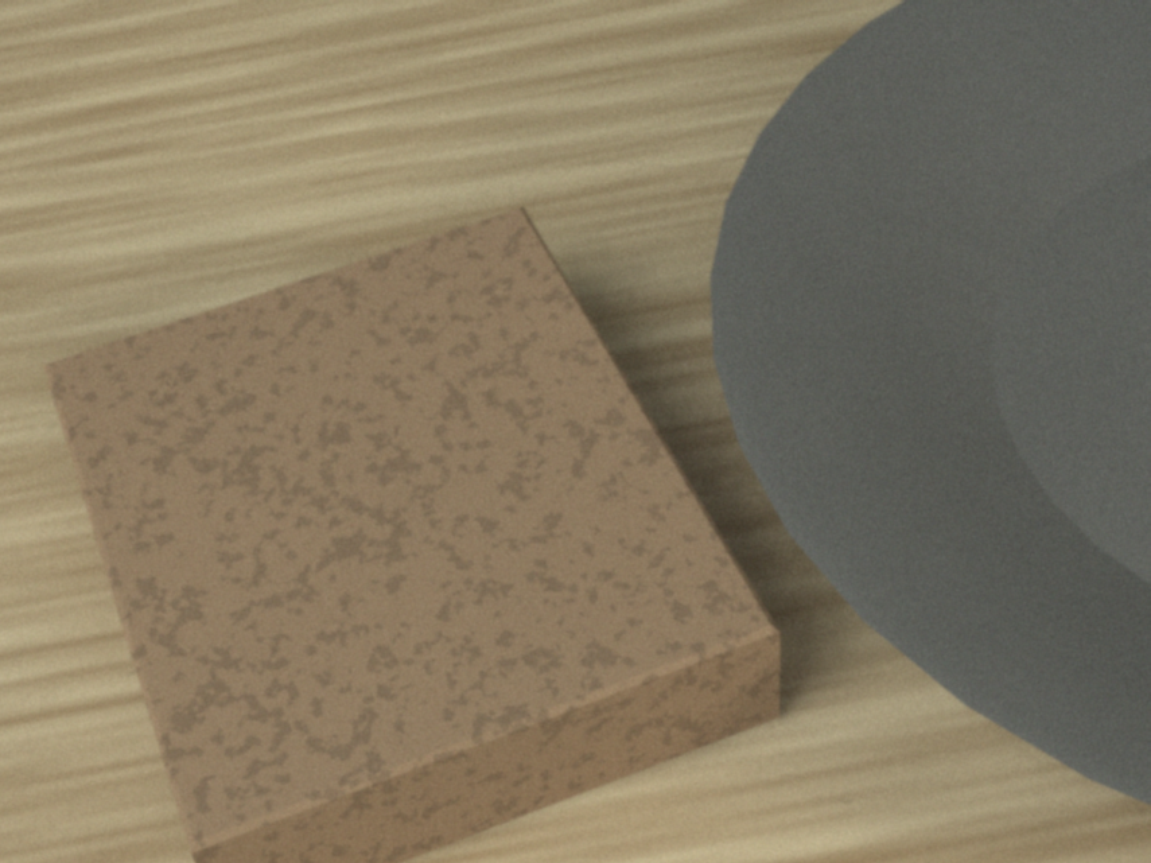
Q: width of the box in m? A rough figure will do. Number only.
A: 0.08
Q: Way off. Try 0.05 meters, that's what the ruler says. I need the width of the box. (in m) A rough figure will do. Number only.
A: 0.05
